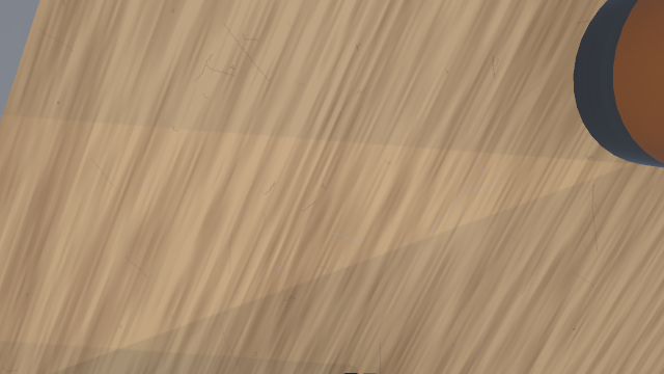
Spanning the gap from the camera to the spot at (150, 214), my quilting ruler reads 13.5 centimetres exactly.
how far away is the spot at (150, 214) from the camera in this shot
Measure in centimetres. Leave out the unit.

13.5

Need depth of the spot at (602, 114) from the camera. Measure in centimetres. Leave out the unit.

12.3

